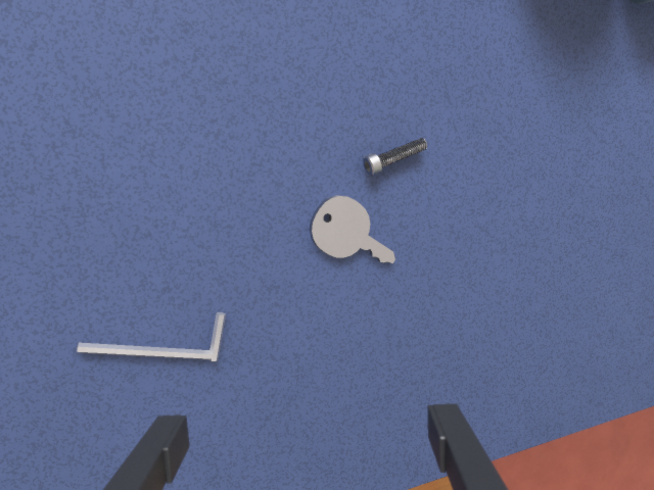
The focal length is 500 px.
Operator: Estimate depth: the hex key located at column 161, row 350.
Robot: 20.6 centimeters.
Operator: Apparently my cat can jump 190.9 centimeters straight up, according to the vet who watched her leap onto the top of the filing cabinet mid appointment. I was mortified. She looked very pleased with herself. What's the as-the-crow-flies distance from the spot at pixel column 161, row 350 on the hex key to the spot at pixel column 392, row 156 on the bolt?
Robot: 12.8 centimeters.
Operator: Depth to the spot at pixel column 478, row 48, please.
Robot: 23.5 centimeters.
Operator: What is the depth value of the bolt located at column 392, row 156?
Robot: 22.1 centimeters.
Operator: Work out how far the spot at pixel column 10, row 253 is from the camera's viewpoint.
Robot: 18.4 centimeters.
